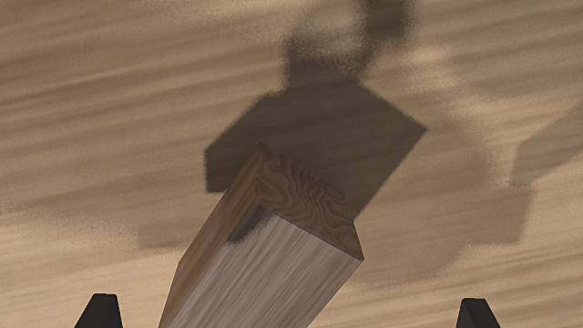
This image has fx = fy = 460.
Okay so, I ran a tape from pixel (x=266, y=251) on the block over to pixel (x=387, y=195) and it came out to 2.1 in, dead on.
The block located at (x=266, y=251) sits 4.3 in from the camera.
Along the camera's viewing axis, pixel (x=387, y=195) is 5.8 in out.
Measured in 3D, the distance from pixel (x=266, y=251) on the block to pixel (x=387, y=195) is 2.1 in.
